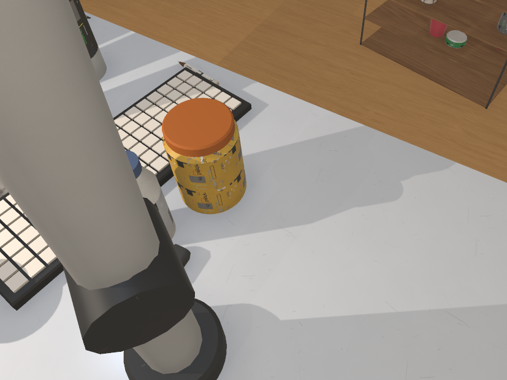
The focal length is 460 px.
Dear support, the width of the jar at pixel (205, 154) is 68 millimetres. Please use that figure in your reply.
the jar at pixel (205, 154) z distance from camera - 412 millimetres
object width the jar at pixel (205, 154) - 68 millimetres
